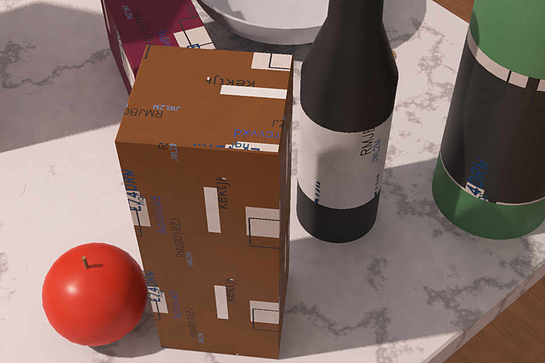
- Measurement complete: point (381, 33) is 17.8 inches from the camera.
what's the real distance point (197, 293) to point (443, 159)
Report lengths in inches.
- around 8.3 inches
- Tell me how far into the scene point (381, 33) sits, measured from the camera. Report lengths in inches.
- 17.8 inches
